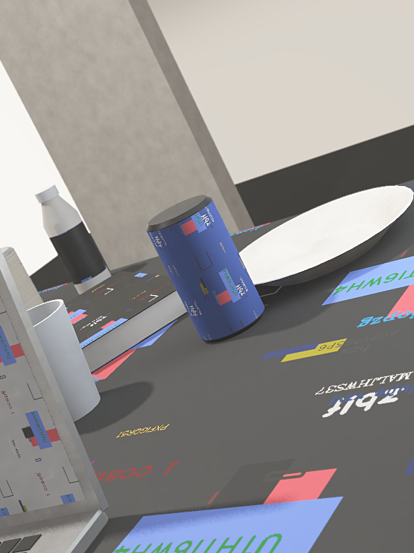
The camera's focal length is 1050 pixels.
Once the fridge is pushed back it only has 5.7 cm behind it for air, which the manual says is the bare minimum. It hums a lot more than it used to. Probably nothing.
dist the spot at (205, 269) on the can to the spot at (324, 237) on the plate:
21.2 cm.
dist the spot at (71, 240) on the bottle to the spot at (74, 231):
1.3 cm.
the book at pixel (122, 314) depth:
108.7 cm.
